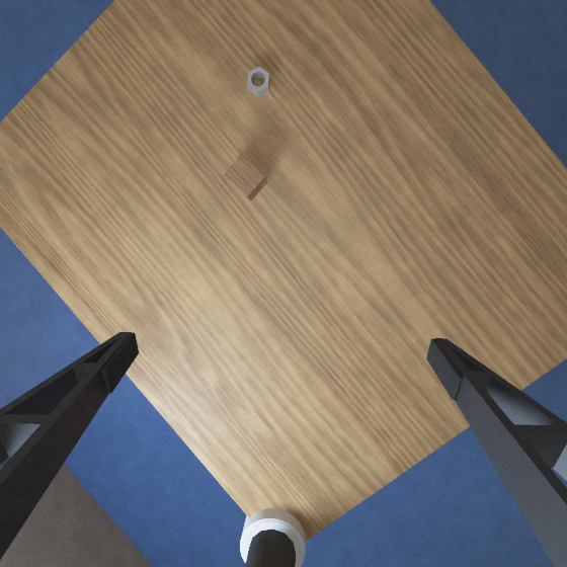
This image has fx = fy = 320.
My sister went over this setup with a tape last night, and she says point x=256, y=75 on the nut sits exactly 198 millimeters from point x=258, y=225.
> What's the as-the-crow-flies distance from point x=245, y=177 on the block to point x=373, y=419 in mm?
385 millimeters.
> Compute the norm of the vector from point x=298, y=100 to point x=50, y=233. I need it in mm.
412 millimeters.
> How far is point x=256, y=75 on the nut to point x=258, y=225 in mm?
198 millimeters.
